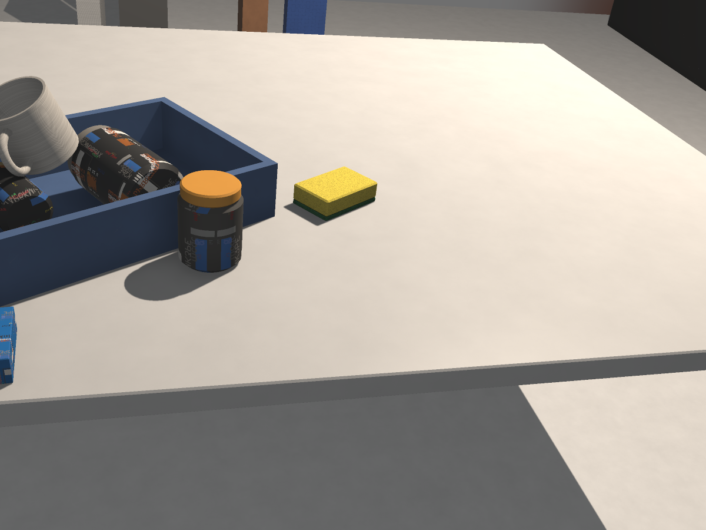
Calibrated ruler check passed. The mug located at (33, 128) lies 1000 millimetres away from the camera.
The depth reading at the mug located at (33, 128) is 1000 millimetres.
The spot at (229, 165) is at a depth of 1170 millimetres.
